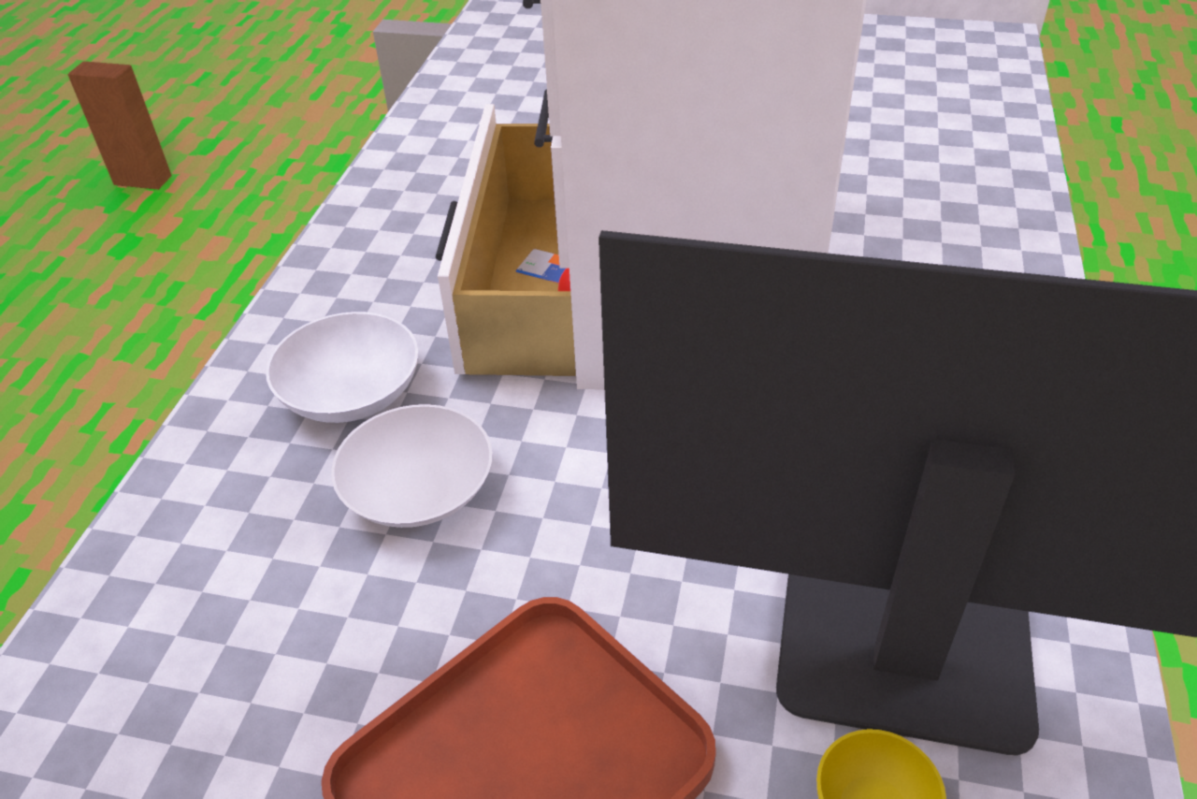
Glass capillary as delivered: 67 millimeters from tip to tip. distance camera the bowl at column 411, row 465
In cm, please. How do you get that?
True size ≈ 16.6 cm
Opposite edges: (334, 488), (490, 443)
Apparent size = √((490 − 334)² + (488 − 443)²) = 162 px
Focal length ≈ 1030 px
Distance = focal length × true size ÷ apparent size = 1030 × 16.6 ÷ 162 = 105.5 cm
